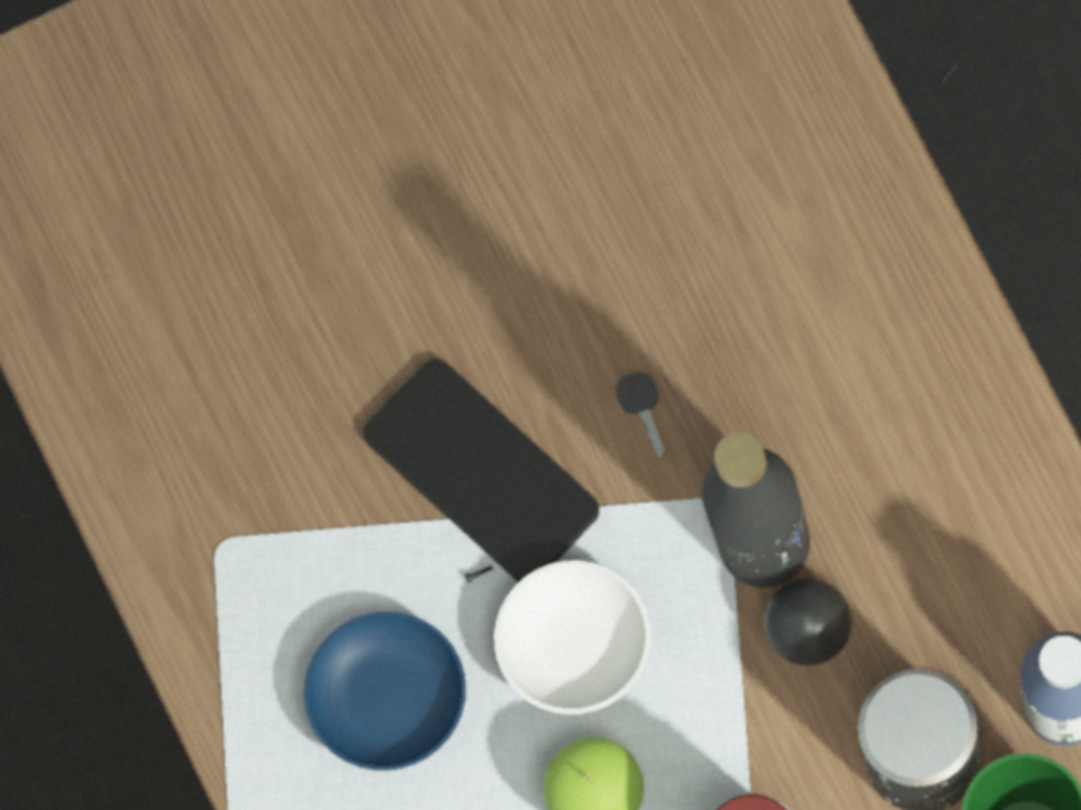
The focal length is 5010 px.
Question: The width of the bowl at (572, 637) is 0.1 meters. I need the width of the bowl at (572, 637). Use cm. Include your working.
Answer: True size ~ 10.0 cm, as given
So the width is 10.0 cm.
